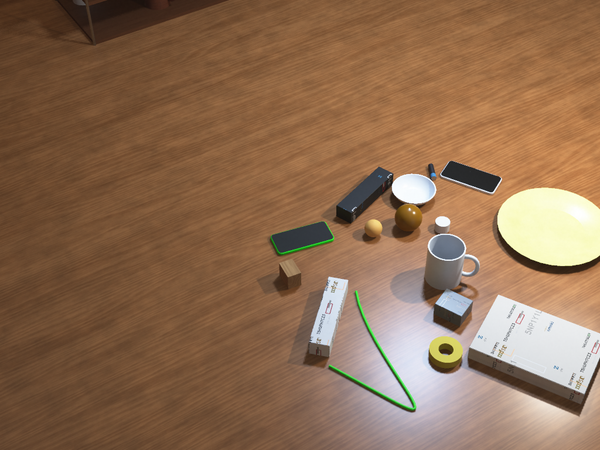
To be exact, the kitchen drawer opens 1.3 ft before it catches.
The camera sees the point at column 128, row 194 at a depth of 7.9 ft.
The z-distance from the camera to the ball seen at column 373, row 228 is 7.5 ft.
